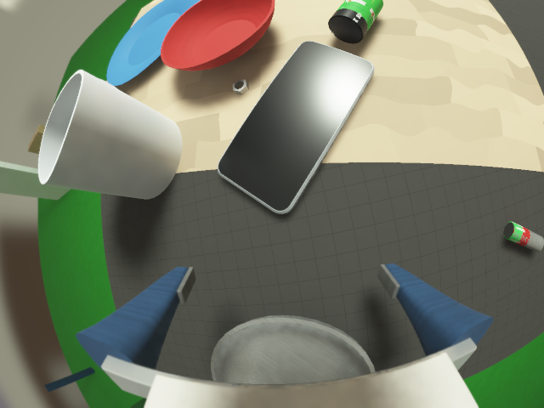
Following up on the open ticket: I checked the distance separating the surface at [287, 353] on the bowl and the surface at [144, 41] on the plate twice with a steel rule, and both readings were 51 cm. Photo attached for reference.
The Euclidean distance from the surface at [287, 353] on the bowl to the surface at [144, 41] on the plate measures 51 cm.
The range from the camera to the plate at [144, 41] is 27.6 cm.
